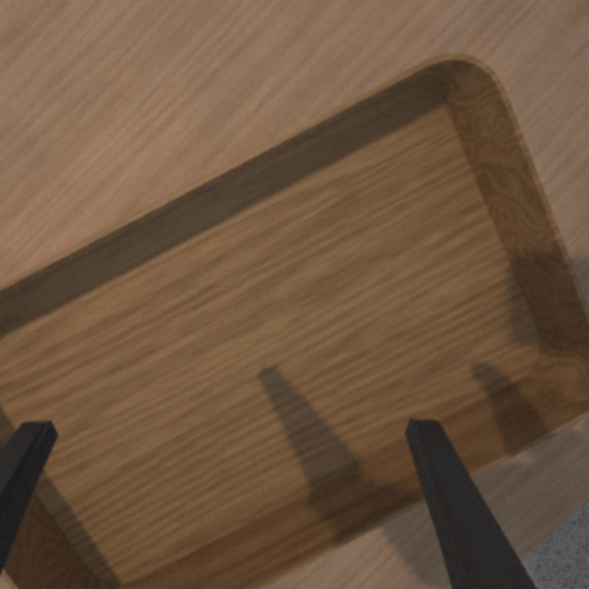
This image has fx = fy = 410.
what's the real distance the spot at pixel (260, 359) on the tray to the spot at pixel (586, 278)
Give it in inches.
8.1 inches.

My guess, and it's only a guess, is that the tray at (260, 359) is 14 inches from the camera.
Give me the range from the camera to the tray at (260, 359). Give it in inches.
9.5 inches.

